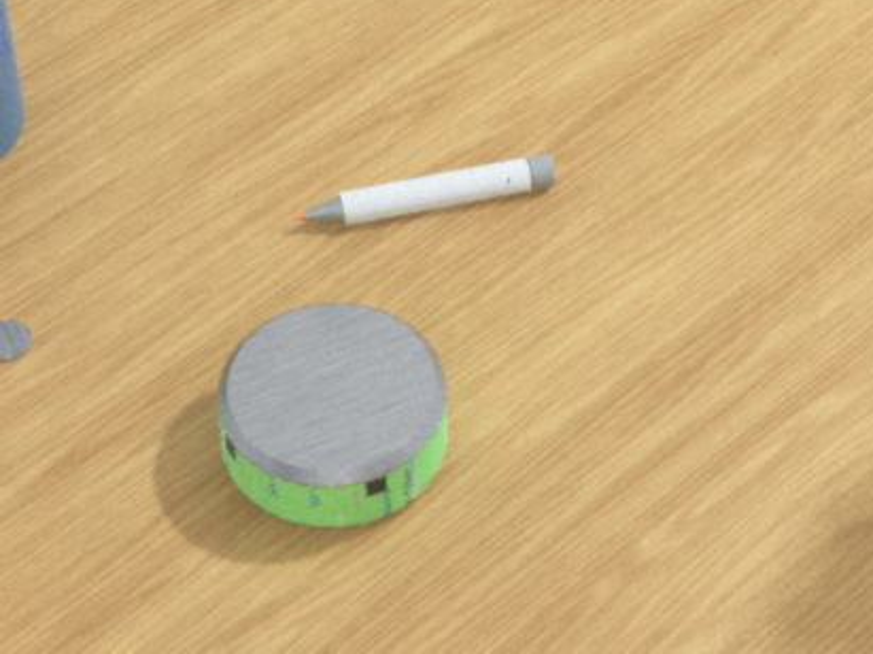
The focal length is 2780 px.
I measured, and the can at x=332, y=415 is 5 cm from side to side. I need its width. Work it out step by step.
Physical span = 5.0 cm, as given
There's nothing to calculate: the width is 5.0 cm.
